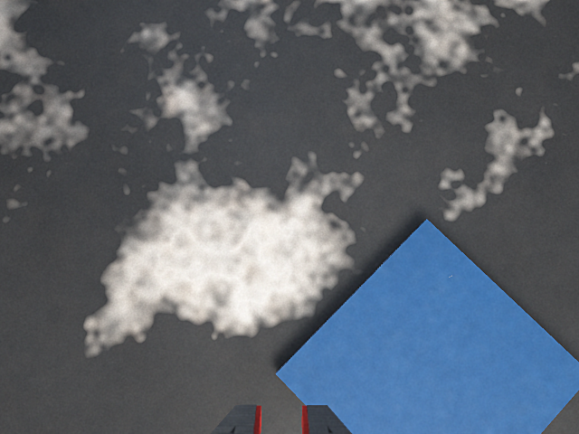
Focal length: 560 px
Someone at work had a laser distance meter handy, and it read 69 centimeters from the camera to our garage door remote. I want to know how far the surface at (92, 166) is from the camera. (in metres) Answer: It's roughly 0.237 meters from the lens.
